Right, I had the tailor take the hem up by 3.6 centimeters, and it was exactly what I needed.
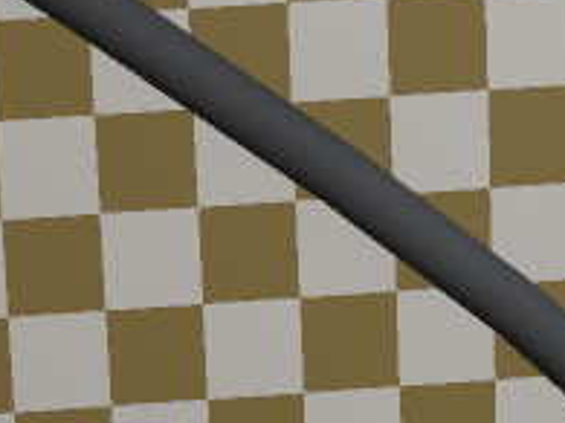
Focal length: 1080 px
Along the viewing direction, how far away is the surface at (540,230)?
Around 11 centimeters.

